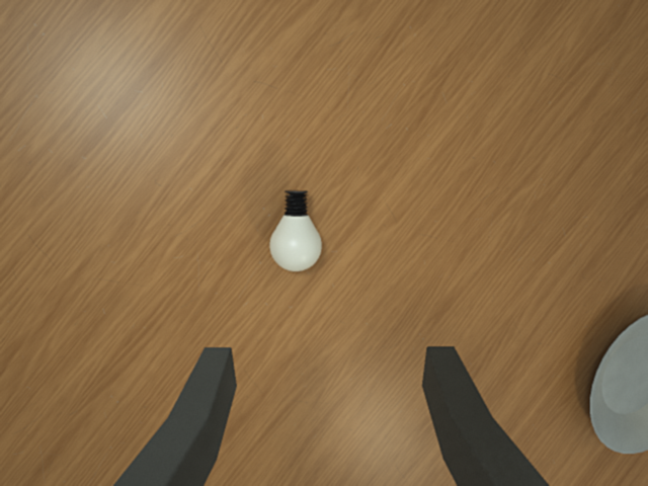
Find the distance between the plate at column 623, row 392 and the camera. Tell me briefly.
Depth: 0.417 m.
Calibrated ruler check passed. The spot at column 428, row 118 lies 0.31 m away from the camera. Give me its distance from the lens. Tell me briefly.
0.31 m from the camera.
